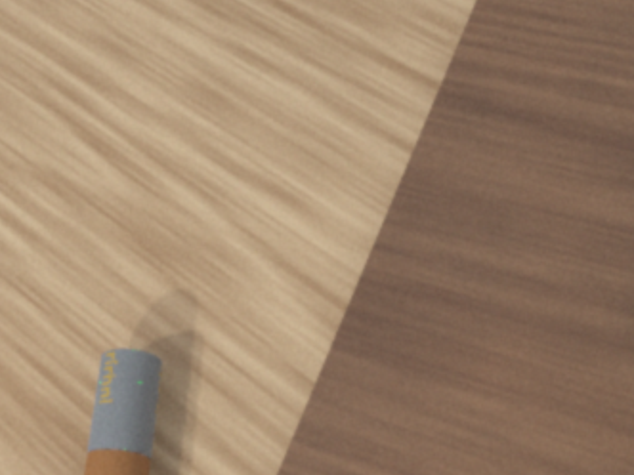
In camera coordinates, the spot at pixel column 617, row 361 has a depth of 0.22 m.
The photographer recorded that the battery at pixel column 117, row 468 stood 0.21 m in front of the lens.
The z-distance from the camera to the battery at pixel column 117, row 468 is 0.21 m.
